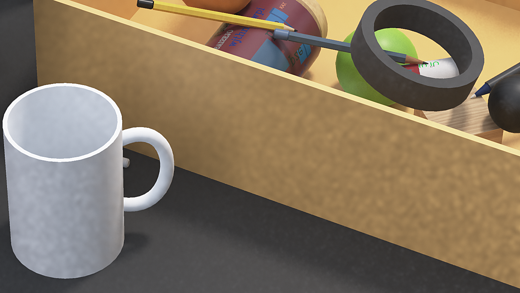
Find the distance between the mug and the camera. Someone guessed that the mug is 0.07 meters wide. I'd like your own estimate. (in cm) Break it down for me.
Physical size ≈ 11.8 cm
Opposite edges: (7, 185), (173, 173)
Size in pixels = √((173 - 7)² + (185 - 173)²) = 166 px
Focal length ≈ 2030 px
Depth = focal length · physical size / size in pixels = 2030 · 11.8 / 166 = 144.3 cm
